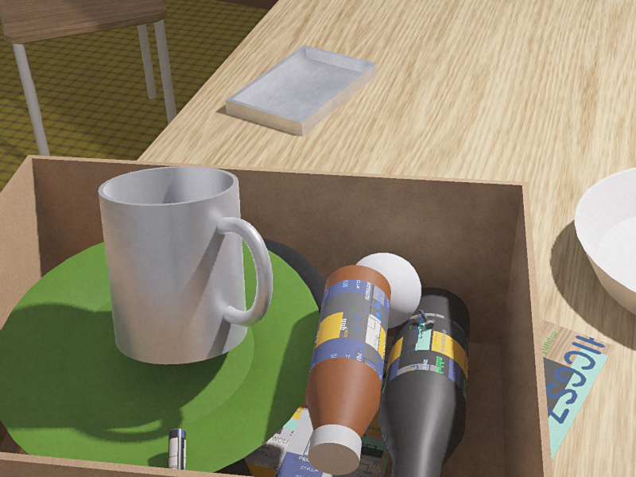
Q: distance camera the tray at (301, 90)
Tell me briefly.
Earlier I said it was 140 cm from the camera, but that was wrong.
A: Somewhere near 116.9 cm.
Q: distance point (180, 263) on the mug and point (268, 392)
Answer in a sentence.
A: I get 10.9 cm.
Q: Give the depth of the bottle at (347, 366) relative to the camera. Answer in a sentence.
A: That's 54.5 cm.
